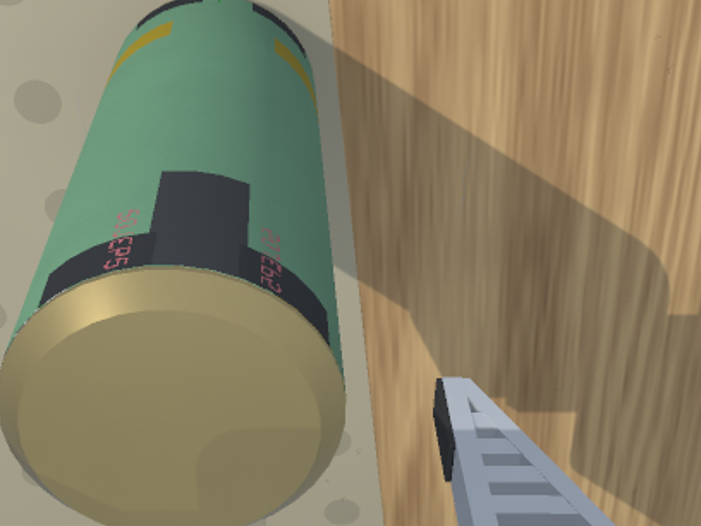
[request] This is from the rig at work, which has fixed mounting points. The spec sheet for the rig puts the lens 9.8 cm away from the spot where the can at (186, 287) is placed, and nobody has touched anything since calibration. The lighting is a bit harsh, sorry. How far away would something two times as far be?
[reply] It works out to 19.6 cm.
